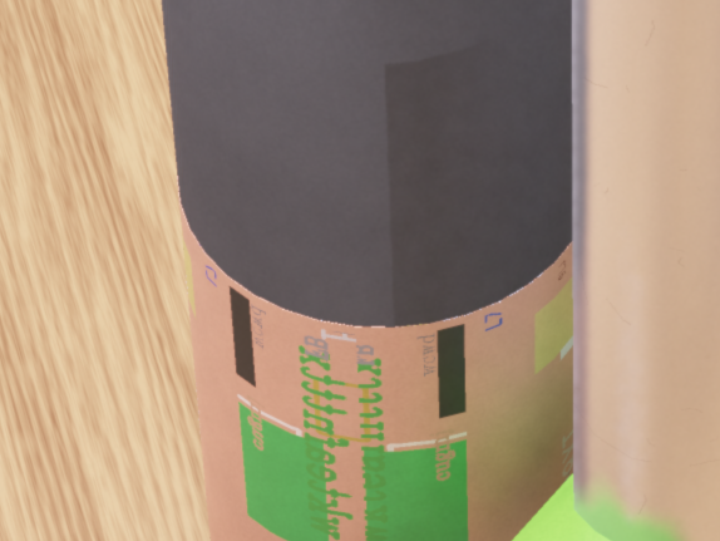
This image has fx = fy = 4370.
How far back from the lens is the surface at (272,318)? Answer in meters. approx. 0.896 meters
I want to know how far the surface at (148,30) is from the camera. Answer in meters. approx. 1.162 meters
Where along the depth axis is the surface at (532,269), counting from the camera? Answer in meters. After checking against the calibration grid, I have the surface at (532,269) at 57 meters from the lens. That 57 meters doesn't fit this picture. I'd estimate 0.892 meters.
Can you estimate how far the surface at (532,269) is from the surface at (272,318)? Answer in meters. approx. 0.054 meters
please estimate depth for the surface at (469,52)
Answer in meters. approx. 0.833 meters
